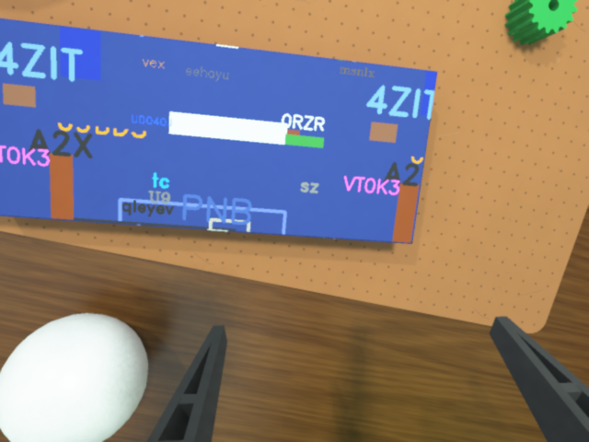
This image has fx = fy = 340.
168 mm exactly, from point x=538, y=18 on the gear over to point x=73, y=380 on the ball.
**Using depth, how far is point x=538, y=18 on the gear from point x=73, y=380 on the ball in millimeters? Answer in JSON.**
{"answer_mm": 168}

